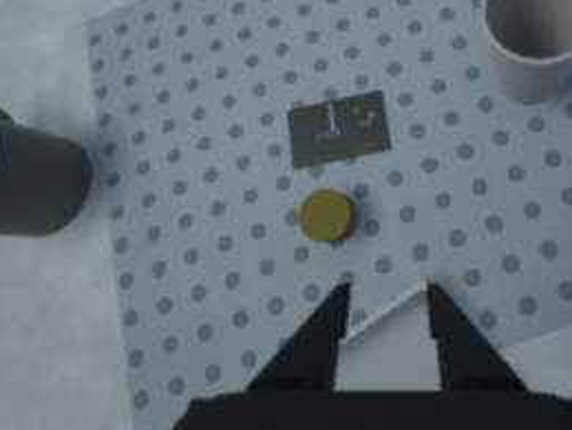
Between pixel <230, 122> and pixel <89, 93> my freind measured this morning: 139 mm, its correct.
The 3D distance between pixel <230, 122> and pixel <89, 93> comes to 139 mm.
